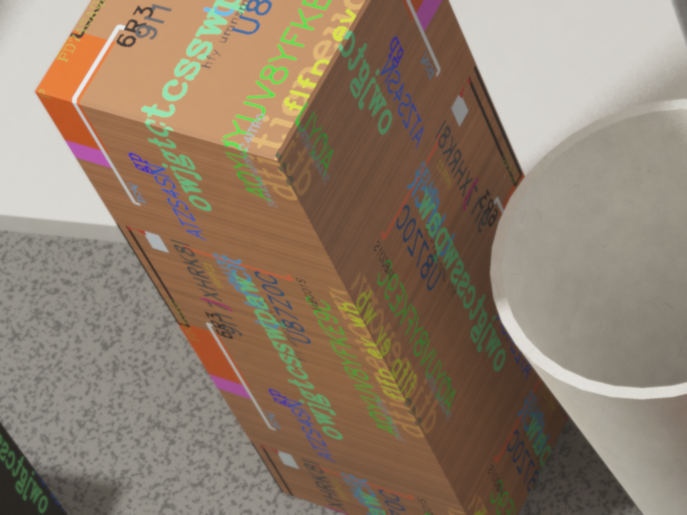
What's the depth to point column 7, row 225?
Roughly 103.7 cm.
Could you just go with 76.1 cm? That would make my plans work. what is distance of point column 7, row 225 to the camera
Roughly 103.7 cm.
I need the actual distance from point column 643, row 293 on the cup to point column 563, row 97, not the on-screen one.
Roughly 11.1 cm.
